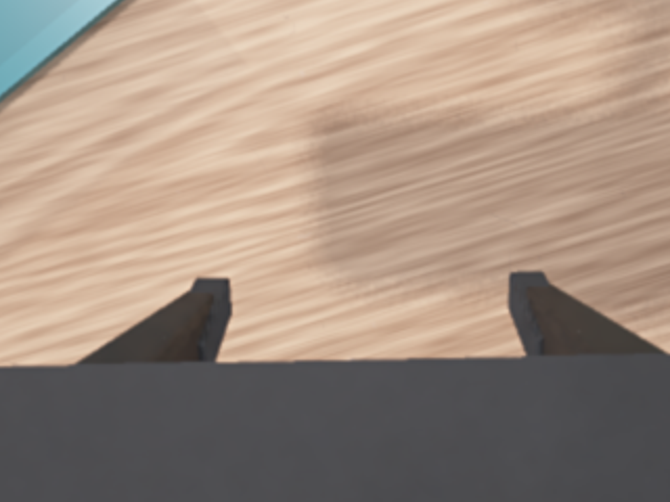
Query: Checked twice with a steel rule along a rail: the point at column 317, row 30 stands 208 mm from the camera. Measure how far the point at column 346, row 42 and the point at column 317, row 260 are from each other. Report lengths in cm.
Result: 6.4
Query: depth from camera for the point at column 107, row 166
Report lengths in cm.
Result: 22.3
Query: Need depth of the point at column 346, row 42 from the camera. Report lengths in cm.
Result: 20.9
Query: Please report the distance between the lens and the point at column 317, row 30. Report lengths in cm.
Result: 20.8
